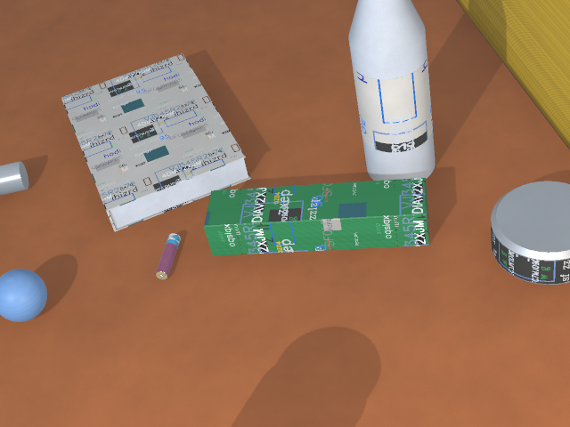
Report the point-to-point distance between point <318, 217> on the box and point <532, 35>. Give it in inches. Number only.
10.5
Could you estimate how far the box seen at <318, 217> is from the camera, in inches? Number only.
30.6
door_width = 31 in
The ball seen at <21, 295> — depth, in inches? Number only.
30.3
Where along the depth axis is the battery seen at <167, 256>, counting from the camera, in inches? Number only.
31.9
